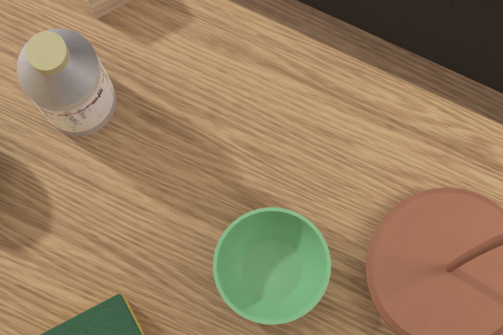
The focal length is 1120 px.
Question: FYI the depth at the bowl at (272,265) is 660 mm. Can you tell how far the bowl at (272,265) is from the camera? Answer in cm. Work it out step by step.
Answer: Depth = 66.0 cm, as given
No estimate is needed, so the answer is 66.0 cm.
